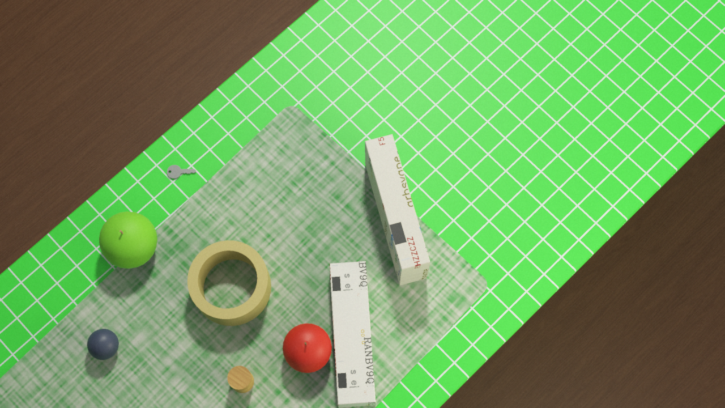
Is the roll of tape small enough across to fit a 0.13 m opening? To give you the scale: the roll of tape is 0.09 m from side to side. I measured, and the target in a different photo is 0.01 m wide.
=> yes
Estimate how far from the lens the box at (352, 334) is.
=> The depth is 1.19 m.
